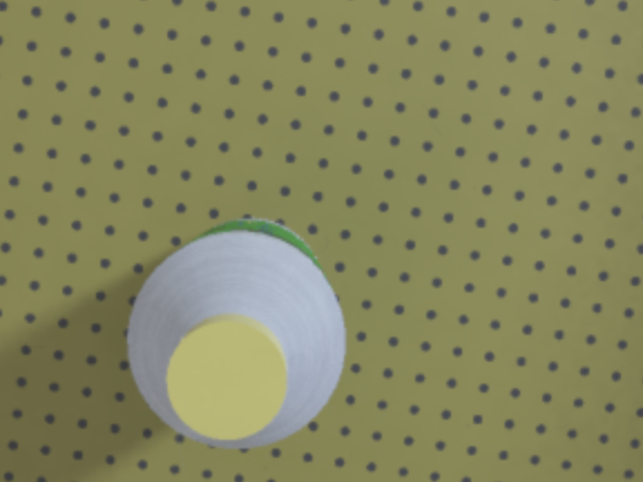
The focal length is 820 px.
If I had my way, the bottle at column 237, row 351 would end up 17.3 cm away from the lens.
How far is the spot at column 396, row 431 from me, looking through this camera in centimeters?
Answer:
Roughly 37.1 cm from the viewpoint.
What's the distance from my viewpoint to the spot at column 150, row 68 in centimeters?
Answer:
35.4 cm or so.
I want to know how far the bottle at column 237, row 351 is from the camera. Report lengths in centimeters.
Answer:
Its depth is about 20.3 cm.
